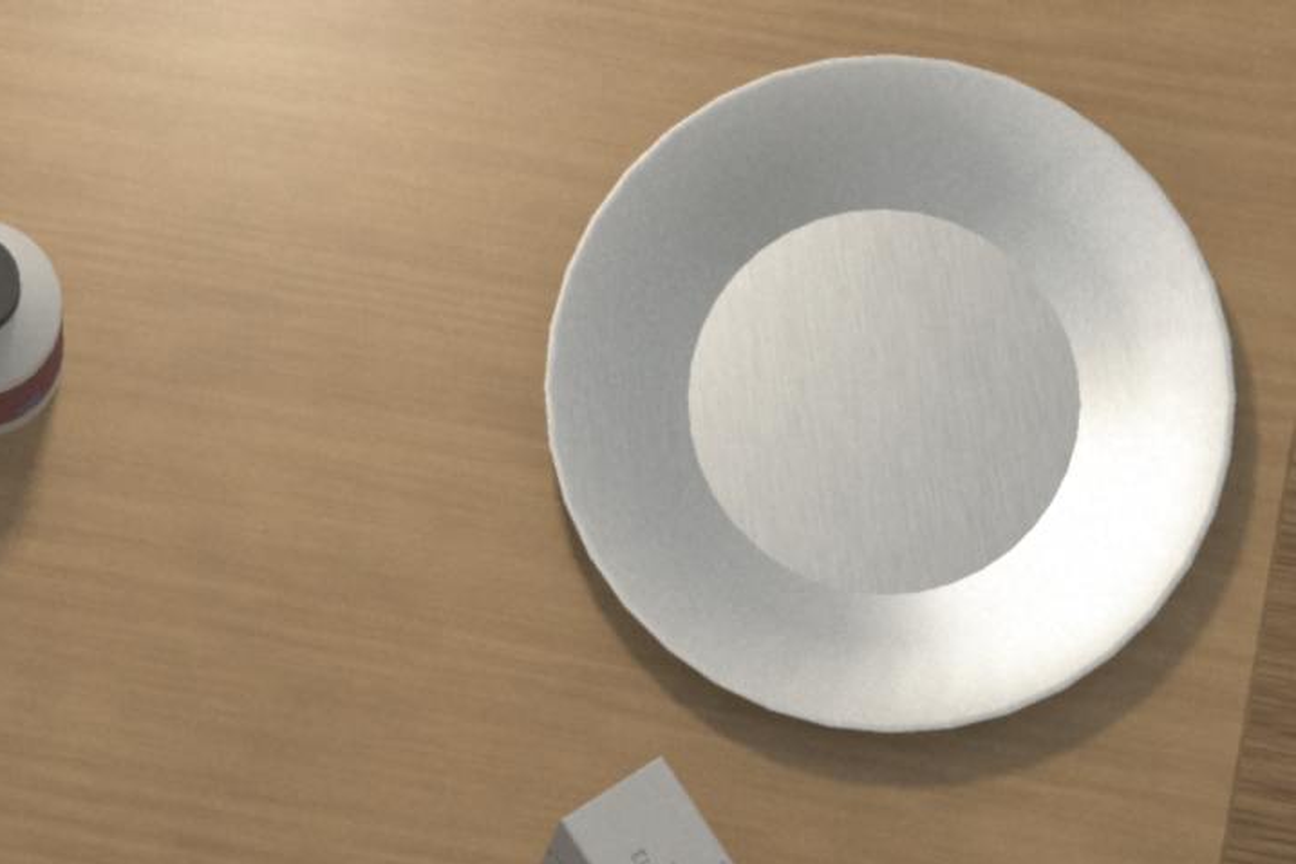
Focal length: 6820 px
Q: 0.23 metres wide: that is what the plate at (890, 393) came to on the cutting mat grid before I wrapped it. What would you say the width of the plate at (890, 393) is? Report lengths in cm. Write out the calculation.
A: True size = 23.0 cm (from the question)
There's nothing to calculate: the width is 23.0 cm.
